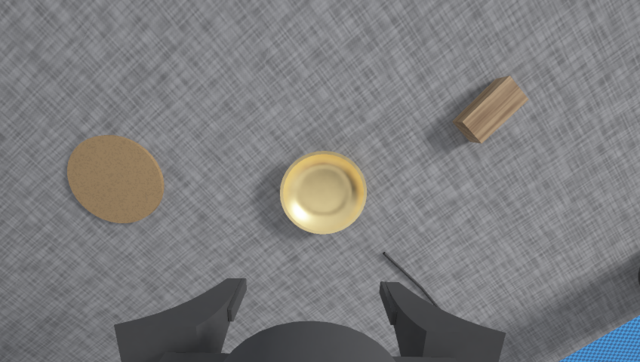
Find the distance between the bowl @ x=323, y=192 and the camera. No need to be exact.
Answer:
24 centimeters.
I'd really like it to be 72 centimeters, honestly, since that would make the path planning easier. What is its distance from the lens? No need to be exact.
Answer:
24 centimeters.
